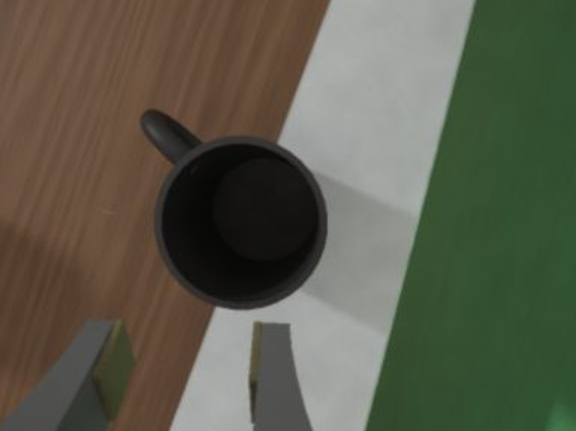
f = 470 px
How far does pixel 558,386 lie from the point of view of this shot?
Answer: Approx. 359 mm.
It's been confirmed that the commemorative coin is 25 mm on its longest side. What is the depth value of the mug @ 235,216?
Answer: Approx. 284 mm.
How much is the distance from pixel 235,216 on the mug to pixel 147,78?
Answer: Approx. 99 mm.
